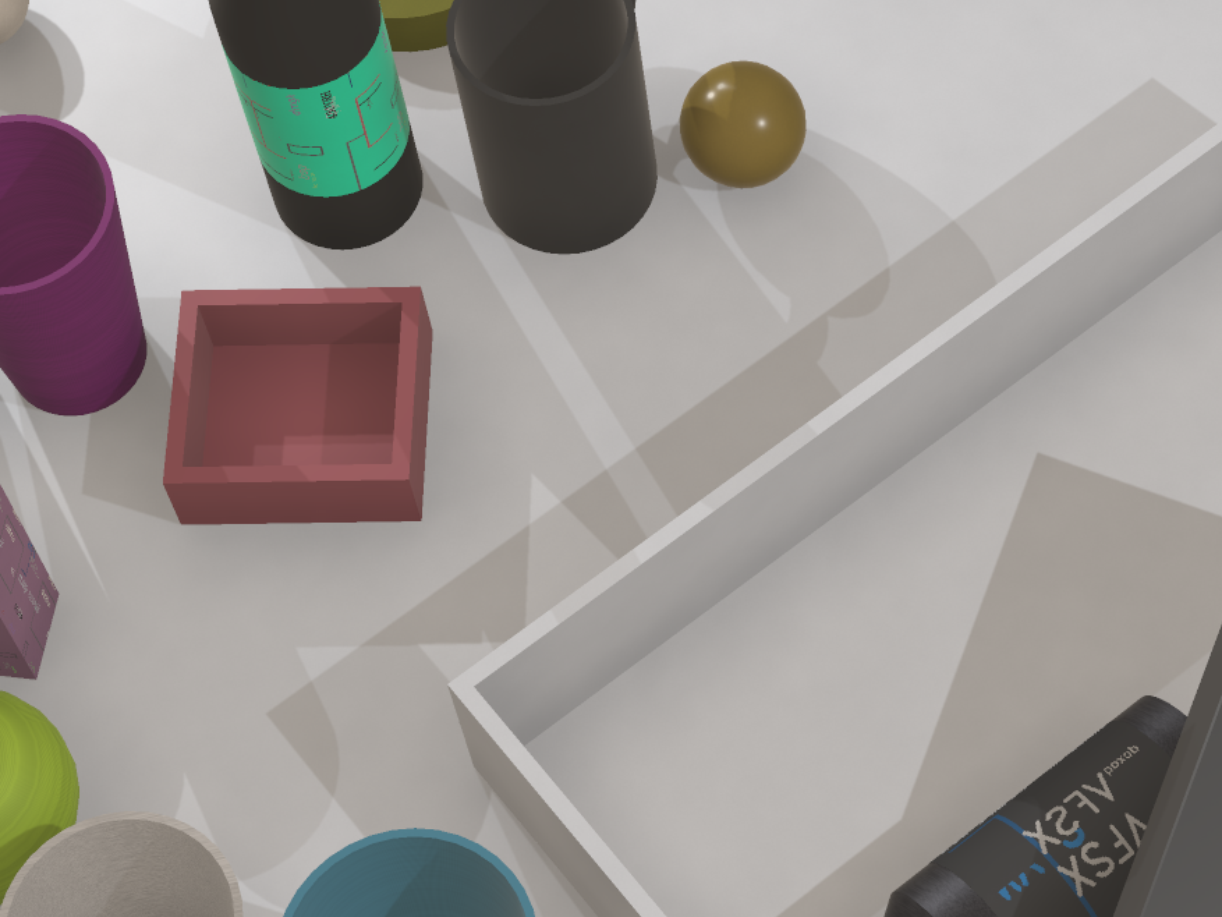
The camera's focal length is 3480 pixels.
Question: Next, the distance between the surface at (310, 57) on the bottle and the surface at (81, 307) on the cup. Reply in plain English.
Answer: Around 0.12 metres.

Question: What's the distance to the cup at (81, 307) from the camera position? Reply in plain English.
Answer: 1.27 metres or so.

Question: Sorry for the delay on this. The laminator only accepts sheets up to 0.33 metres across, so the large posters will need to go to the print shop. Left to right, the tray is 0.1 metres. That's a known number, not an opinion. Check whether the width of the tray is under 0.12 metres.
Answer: yes

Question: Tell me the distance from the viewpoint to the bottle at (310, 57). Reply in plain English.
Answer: The depth is 1.31 metres.

